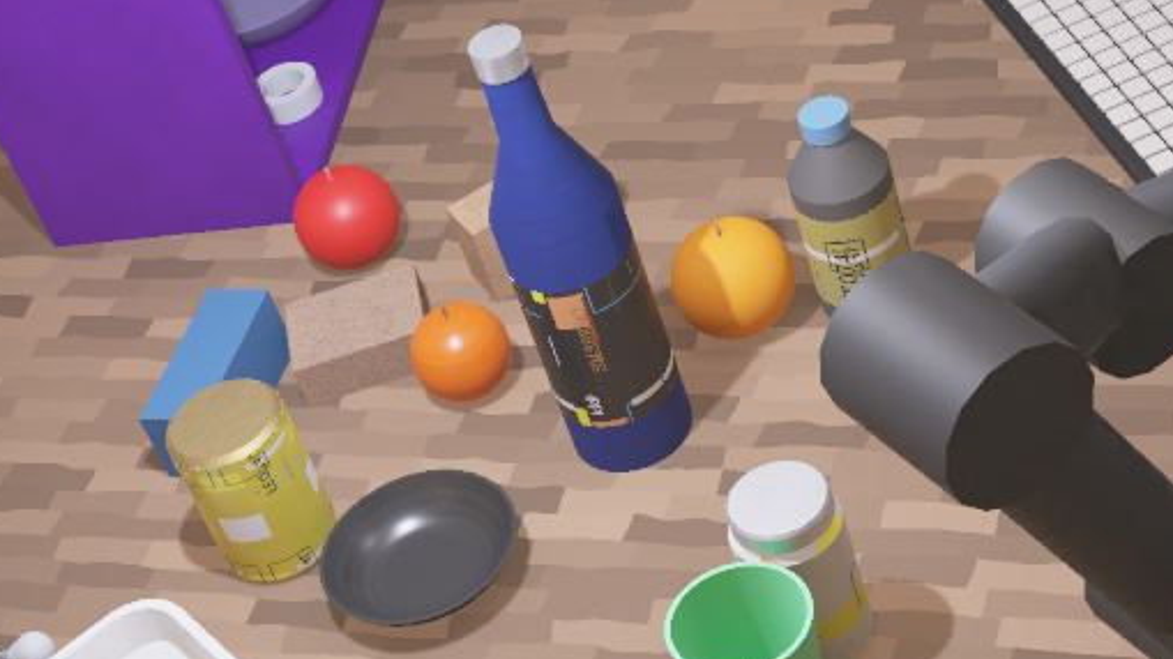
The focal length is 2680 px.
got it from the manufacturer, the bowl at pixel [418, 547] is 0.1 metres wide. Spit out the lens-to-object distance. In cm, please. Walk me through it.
True size ≈ 10.0 cm (as stated)
Edge pixels: (328, 593), (510, 503)
Apparent size = √((510 - 328)² + (593 - 503)²) = 203 px
Distance = focal length · true size / apparent size = 2680 · 10.0 / 203 = 132.0 cm
